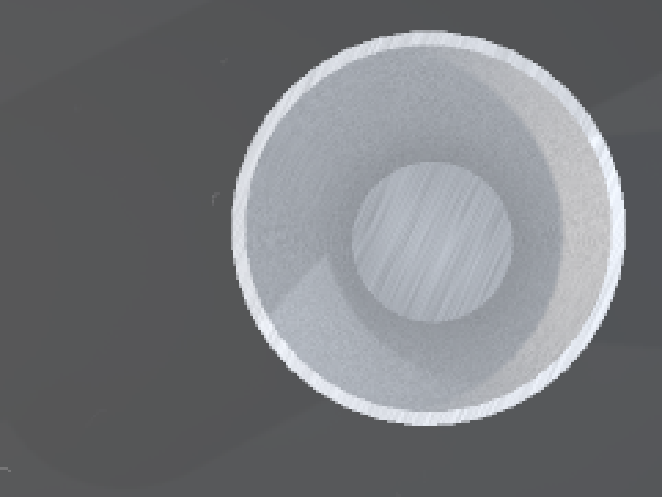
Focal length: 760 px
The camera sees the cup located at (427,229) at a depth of 258 millimetres.
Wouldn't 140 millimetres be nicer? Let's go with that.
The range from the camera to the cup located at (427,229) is 258 millimetres.
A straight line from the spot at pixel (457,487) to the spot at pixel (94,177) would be 166 millimetres long.
